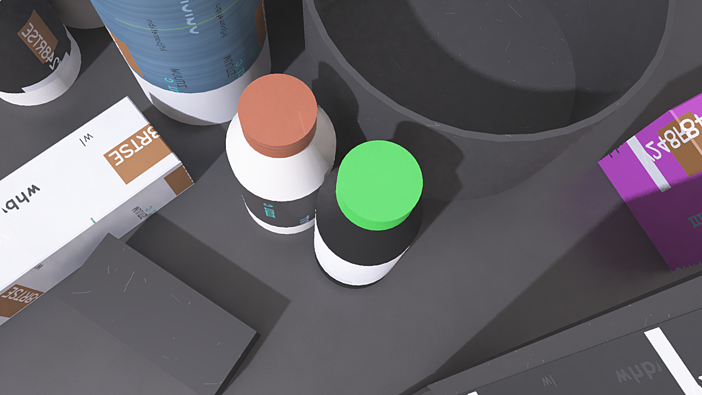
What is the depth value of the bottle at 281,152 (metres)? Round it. 0.22 m.
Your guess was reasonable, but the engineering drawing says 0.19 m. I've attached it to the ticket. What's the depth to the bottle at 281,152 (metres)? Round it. 0.19 m.
